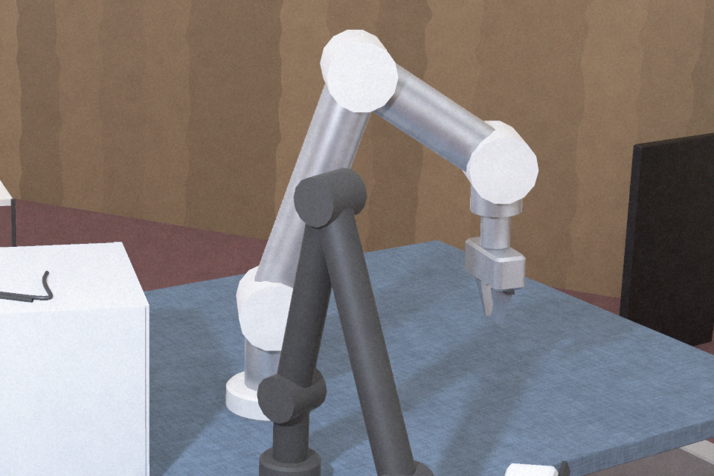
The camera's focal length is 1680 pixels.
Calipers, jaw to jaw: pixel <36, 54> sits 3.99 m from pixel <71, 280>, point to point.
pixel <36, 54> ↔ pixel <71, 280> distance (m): 3.99
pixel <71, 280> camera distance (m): 2.18
